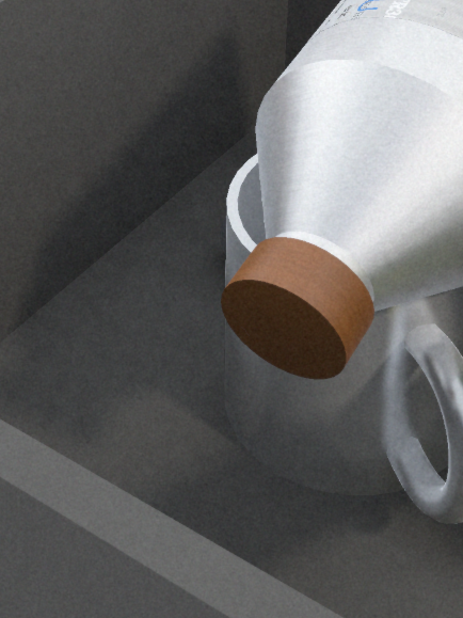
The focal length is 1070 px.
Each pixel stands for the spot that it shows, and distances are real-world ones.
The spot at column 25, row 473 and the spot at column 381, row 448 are 15.2 cm apart.
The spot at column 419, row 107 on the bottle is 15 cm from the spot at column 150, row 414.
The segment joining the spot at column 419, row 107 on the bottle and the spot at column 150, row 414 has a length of 15 cm.
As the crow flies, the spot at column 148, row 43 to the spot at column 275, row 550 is 17.4 cm.
